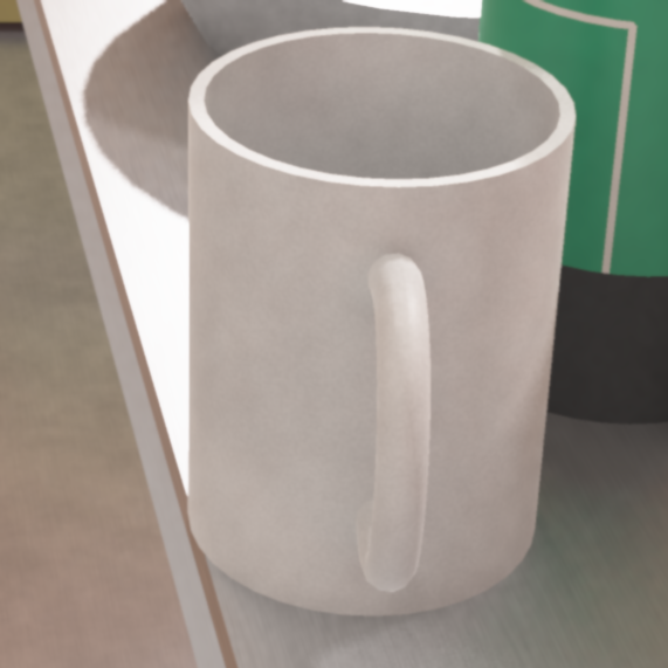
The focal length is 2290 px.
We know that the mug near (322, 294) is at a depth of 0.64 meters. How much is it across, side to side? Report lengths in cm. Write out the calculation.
Distance = 64.0 cm, as given
Opposite edges: (188, 321), (555, 321)
Size in pixels = 555 - 188 = 367 px
Actual size = distance * size in pixels / focal length = 64.0 * 367 / 2290 = 10.3 cm
